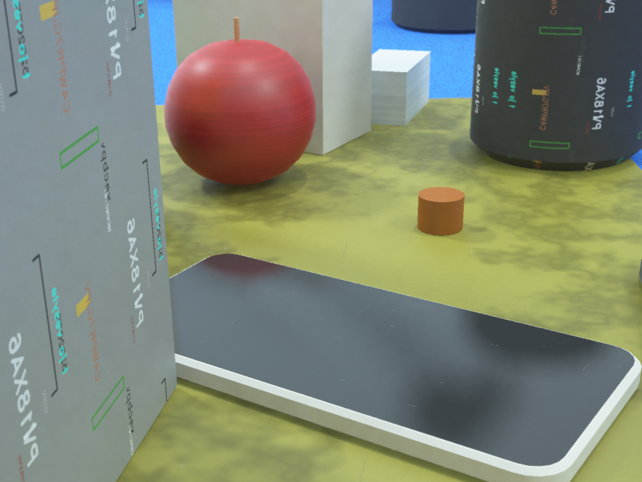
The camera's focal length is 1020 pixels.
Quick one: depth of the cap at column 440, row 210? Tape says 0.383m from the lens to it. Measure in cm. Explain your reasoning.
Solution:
Depth = 38.3 cm, as given
No estimate is needed, so the answer is 38.3 cm.
